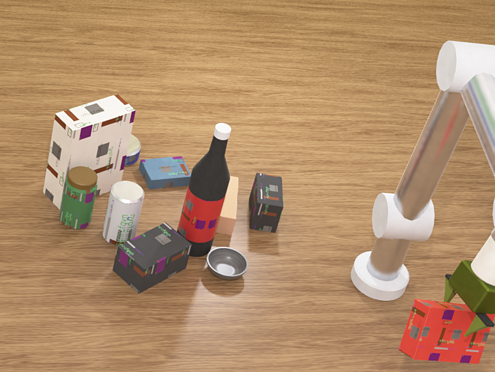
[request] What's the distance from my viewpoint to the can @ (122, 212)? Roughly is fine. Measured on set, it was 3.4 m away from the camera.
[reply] It's 3.4 m away.
